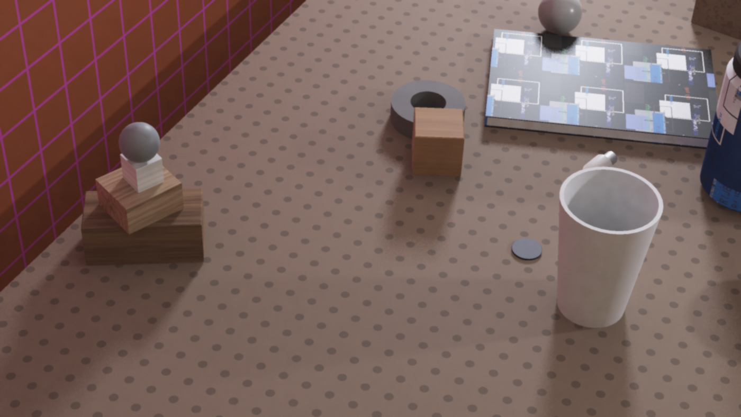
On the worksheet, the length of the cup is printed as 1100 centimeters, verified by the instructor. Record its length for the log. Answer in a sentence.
Roughly 12 centimeters. The 1100 centimeters figure must have the wrong number or unit.
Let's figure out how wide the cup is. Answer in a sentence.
That'd be about 6.4 centimeters.
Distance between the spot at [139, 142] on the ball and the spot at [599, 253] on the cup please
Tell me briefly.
Roughly 34.4 centimeters in a straight line.
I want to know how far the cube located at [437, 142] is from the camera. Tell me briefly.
Roughly 111.6 centimeters from the viewpoint.
